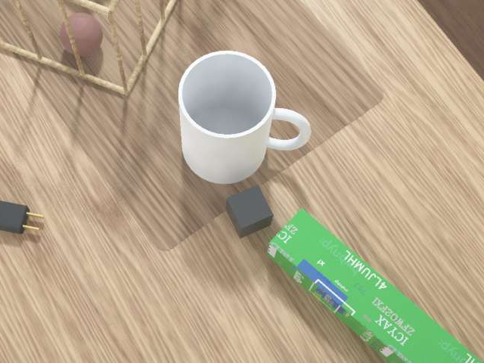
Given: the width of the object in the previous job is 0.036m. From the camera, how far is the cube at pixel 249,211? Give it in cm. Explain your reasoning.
True size ≈ 3.6 cm
Opposite edges: (231, 219), (267, 203)
Apparent size = √((267 − 231)² + (219 − 203)²) = 39 px
Focal length ≈ 760 px
Depth = focal length × true size / apparent size = 760 × 3.6 / 39 = 70.2 cm
